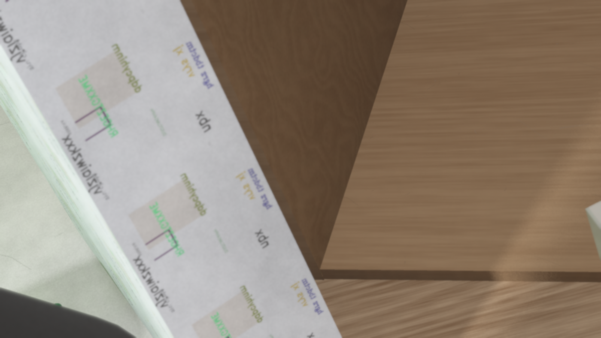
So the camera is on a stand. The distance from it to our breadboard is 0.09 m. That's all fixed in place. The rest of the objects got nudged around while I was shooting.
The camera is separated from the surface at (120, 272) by 0.656 m.
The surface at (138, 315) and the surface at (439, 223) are 0.14 m apart.
